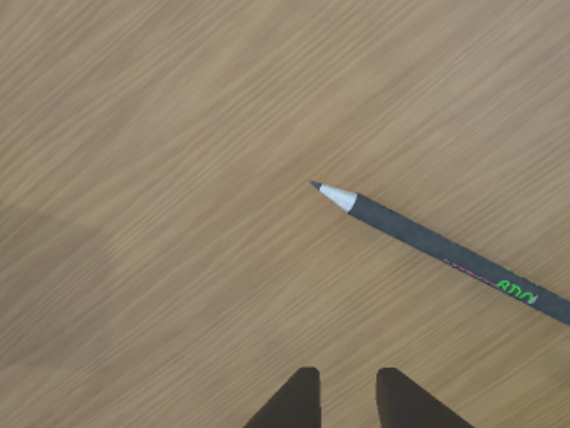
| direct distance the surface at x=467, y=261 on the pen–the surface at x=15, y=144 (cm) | 16.5 |
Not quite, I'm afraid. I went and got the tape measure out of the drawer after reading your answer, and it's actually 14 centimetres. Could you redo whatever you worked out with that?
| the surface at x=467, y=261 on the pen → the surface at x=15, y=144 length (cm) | 14 |
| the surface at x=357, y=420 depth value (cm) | 15.6 |
